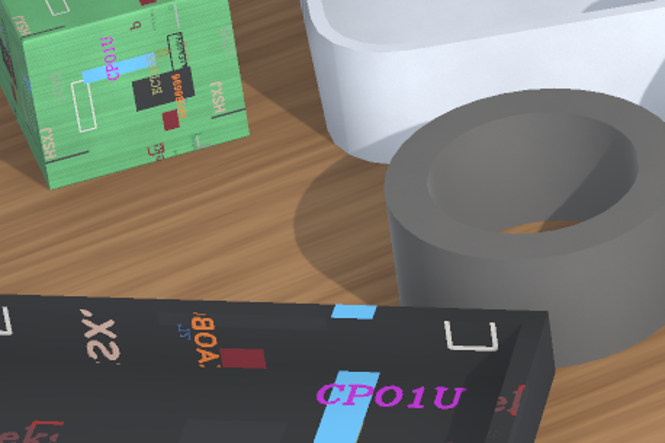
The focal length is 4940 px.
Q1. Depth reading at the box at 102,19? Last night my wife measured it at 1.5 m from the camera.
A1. 1.5 m

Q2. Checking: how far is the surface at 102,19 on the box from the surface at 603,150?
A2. 0.16 m

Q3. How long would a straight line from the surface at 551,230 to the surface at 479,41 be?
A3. 0.06 m

